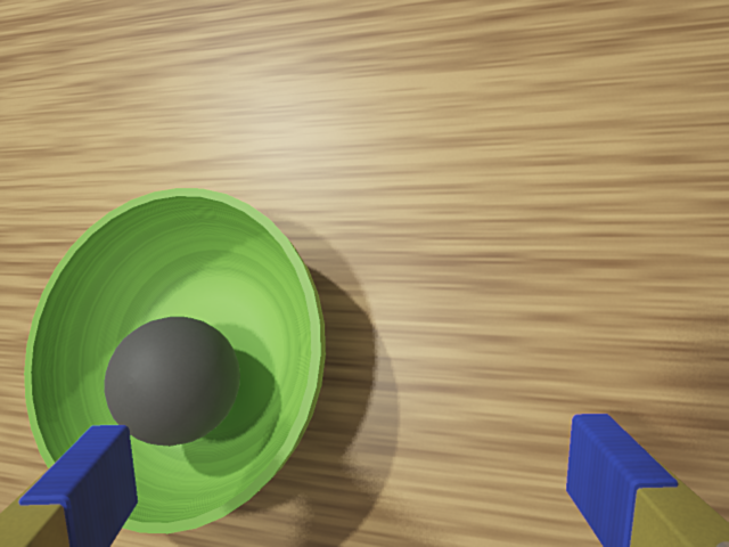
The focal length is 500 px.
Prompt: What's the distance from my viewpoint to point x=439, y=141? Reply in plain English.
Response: It's about 7 inches away.

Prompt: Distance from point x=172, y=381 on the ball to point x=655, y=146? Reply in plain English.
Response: Straight line: 7 inches.

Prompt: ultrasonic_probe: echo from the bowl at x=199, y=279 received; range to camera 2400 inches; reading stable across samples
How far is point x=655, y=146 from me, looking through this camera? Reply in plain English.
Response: About 7 inches from the camera.

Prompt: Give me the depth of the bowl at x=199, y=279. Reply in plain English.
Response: That 2400 inches doesn't fit this picture. I'd estimate 8 inches.

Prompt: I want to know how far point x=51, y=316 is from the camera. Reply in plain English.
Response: 7 inches, roughly.

